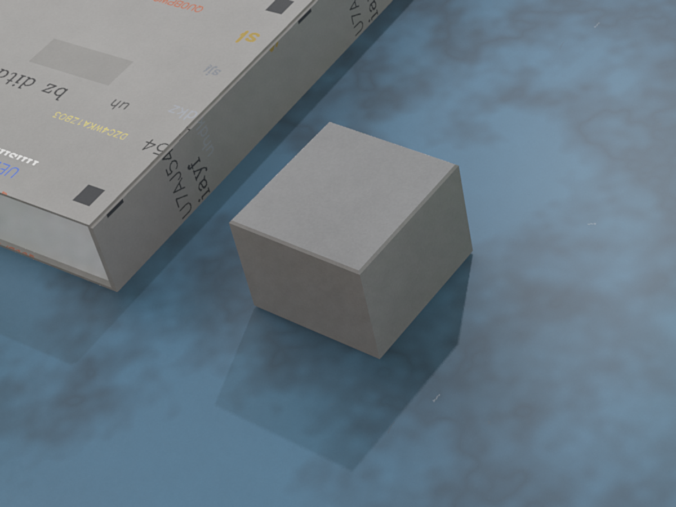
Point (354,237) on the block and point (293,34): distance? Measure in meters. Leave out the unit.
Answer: 0.114
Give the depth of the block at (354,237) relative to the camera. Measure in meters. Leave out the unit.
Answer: 0.427
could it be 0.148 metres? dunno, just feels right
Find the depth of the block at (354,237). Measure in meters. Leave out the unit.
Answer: 0.427
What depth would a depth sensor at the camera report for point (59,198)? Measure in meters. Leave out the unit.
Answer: 0.472
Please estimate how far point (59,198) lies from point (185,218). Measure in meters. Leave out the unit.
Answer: 0.043
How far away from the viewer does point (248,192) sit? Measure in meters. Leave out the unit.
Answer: 0.502
